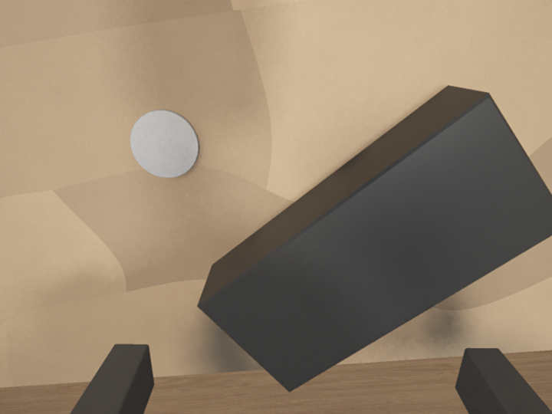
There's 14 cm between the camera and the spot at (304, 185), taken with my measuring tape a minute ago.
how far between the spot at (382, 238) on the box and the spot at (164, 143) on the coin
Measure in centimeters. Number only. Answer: 8
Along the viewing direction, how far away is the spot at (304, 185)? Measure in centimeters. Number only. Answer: 14
